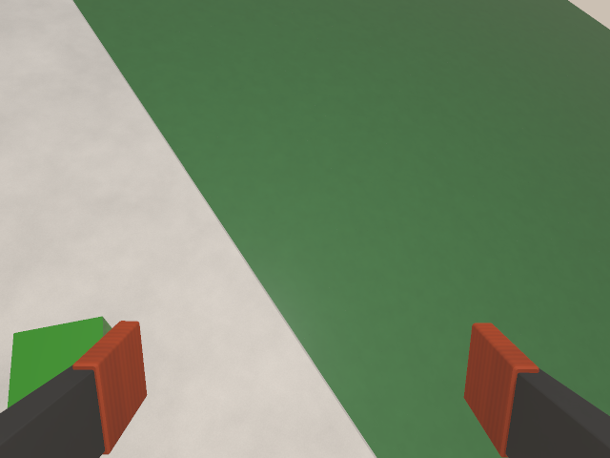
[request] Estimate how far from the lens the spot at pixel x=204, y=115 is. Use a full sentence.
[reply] The camera sees the spot at pixel x=204, y=115 at a depth of 1.577 m.
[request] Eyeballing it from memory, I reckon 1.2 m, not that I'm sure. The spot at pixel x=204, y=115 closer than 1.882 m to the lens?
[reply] Yes
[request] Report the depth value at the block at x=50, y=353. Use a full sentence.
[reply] The distance between the lens and the block at x=50, y=353 is 0.194 m.
